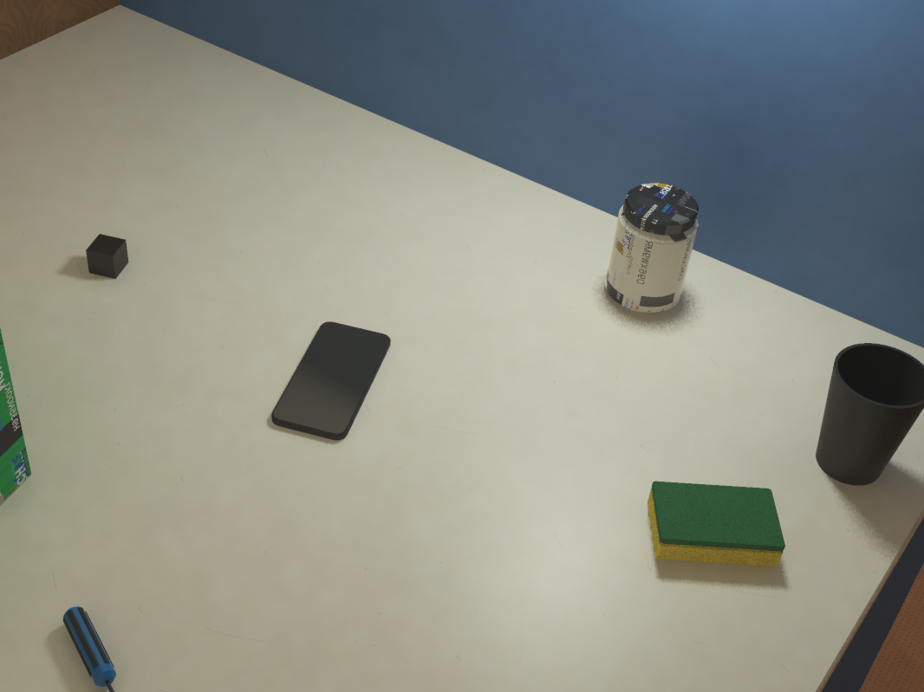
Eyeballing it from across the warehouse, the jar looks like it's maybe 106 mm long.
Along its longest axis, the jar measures 128 mm.
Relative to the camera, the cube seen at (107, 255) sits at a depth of 1266 mm.
